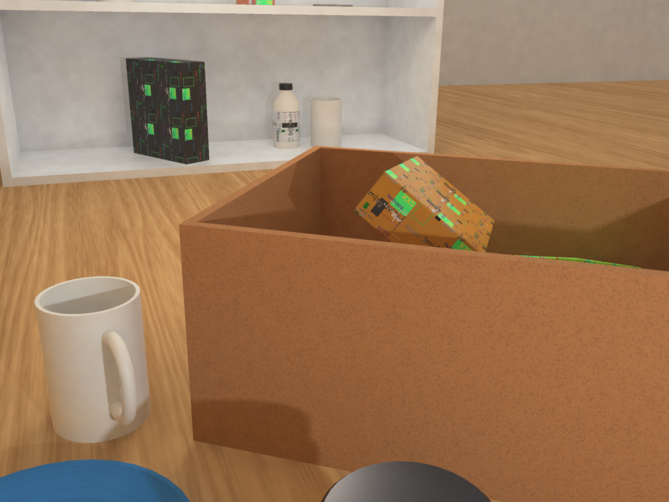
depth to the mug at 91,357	19 inches
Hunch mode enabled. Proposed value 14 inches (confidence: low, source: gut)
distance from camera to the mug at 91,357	19 inches
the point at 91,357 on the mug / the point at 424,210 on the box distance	10 inches
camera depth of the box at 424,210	19 inches
